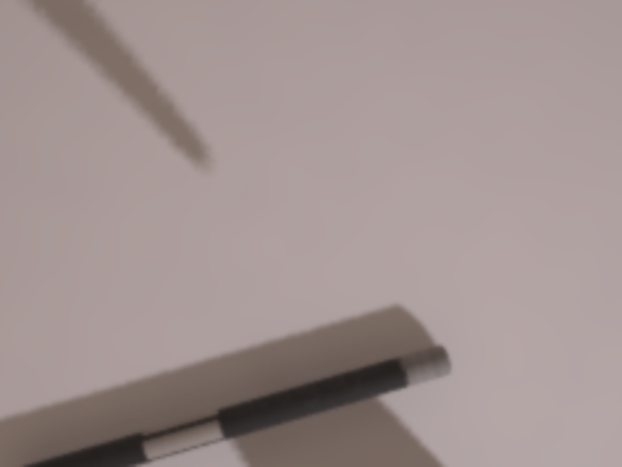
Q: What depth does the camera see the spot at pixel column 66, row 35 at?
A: ~19.4 cm
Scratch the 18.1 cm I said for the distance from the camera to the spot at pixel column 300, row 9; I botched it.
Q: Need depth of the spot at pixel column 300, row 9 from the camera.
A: ~19.5 cm
